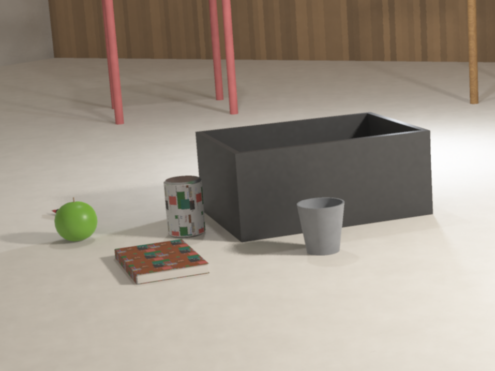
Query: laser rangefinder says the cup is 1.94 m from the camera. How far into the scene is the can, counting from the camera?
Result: 2.12 m
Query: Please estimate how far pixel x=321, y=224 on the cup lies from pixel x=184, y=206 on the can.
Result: 0.32 m
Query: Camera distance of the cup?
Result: 1.94 m
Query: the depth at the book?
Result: 1.92 m
